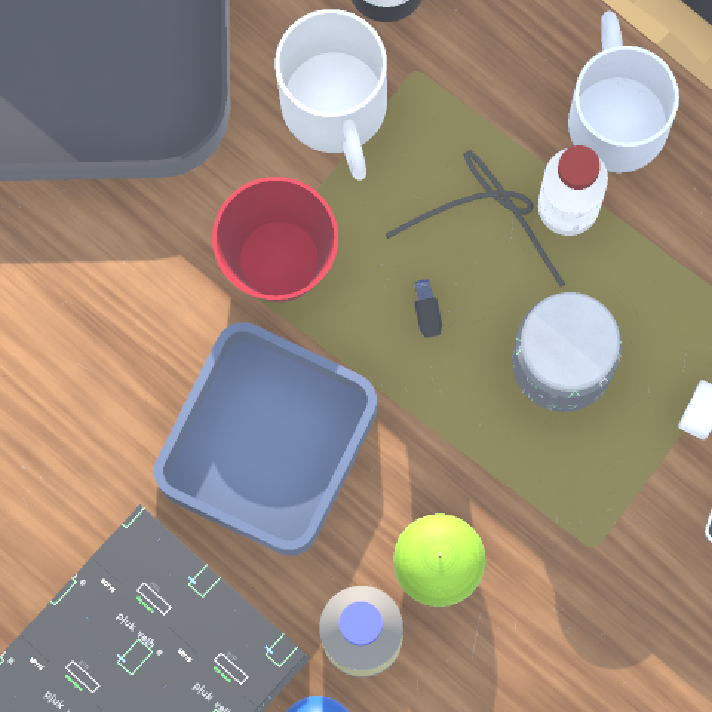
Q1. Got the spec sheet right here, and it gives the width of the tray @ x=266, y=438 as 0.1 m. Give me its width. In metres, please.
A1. 0.1 m

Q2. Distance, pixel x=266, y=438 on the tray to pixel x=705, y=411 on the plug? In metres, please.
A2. 0.25 m

